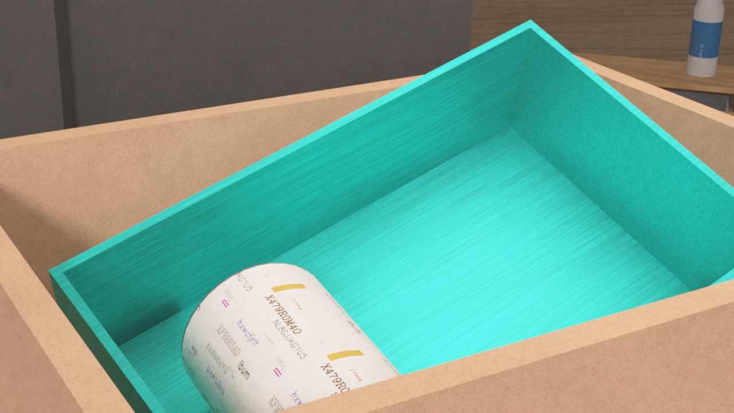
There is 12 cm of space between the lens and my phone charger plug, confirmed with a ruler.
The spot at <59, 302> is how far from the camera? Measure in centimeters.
53.2
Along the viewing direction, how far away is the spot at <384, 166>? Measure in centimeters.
63.6
